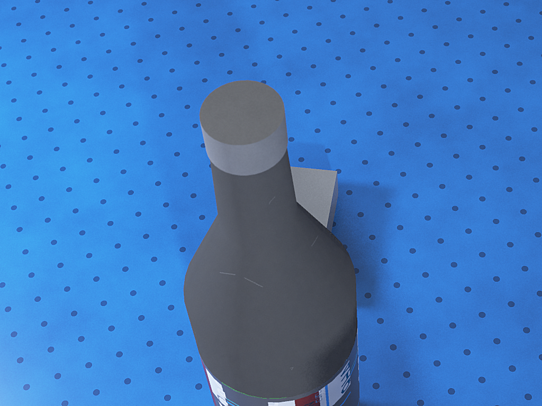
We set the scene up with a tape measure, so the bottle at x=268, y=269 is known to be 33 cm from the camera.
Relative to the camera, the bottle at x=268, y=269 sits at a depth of 33 cm.
